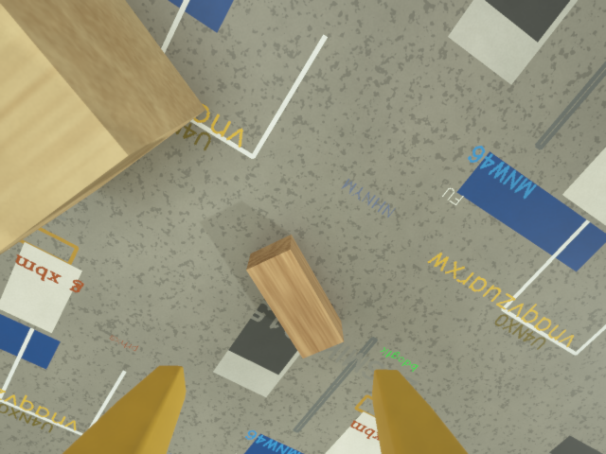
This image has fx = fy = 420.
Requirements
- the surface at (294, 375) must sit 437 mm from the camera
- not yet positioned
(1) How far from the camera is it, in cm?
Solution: 20.4 cm.
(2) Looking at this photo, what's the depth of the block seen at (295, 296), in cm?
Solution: 17 cm.
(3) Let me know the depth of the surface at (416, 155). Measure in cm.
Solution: 16.3 cm.
